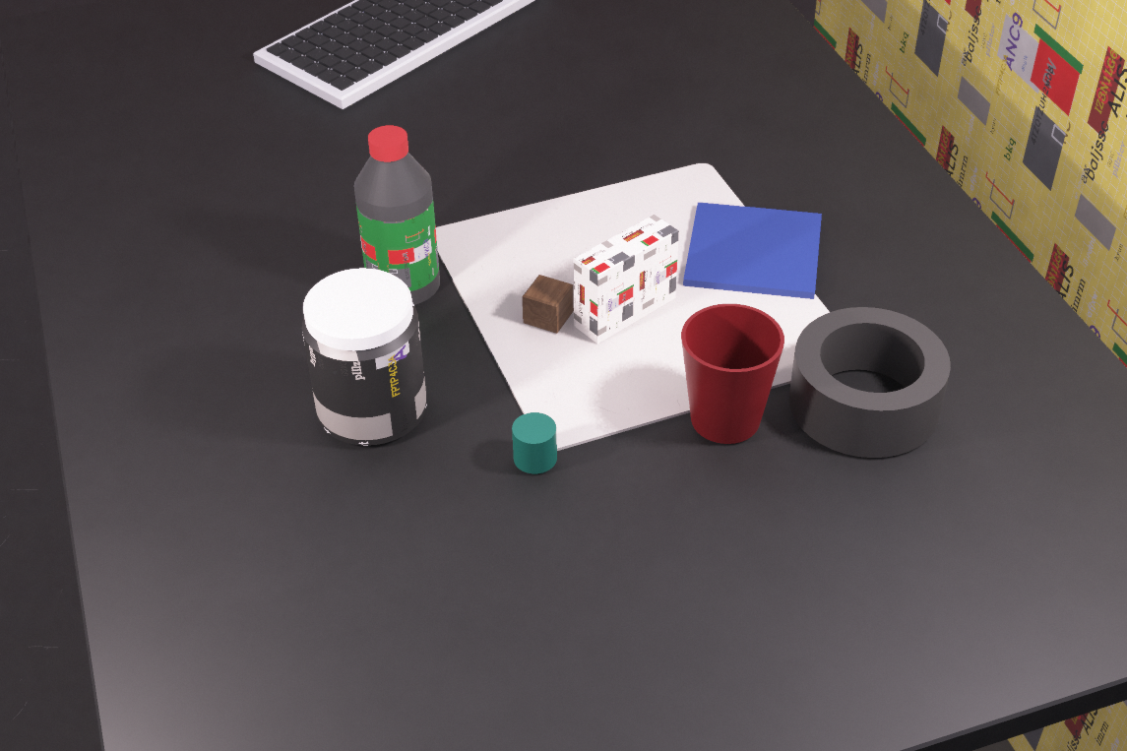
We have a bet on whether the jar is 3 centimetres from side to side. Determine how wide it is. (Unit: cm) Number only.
8
